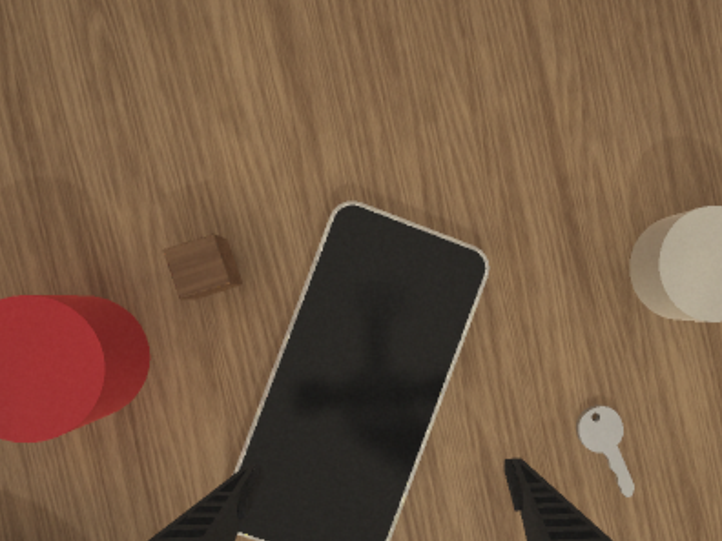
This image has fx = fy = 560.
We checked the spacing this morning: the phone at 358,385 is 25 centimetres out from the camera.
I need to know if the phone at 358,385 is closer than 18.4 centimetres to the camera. no
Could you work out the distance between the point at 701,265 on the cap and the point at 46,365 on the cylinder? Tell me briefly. I get 26.5 centimetres.
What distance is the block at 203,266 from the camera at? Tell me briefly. 24.2 centimetres.
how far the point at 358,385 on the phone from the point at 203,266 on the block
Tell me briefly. It comes to 8.3 centimetres.
